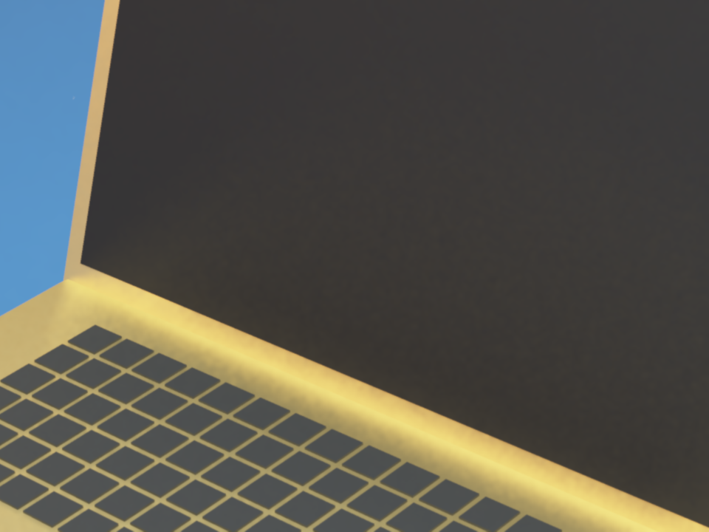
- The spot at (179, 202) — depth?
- Approx. 102.7 cm.
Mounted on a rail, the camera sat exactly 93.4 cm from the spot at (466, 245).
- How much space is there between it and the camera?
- 93.4 cm.
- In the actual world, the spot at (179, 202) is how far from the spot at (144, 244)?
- Approx. 2.8 cm.
